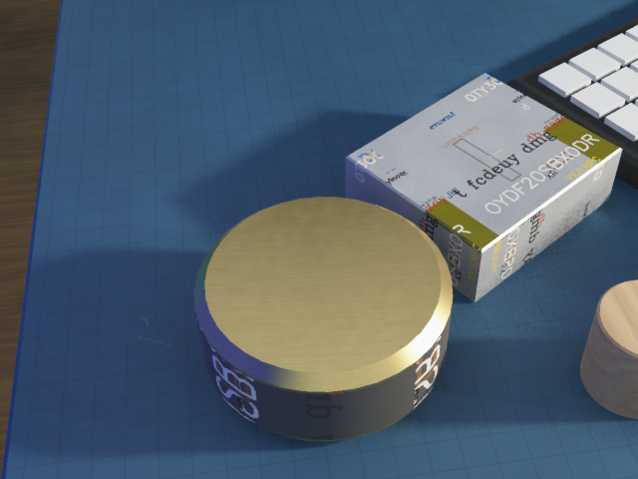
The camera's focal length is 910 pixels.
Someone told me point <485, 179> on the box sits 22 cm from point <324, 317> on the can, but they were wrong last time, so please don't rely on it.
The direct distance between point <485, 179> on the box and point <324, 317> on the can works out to 9.4 cm.
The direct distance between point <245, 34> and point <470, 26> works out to 11.4 cm.
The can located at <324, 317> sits 28.3 cm from the camera.
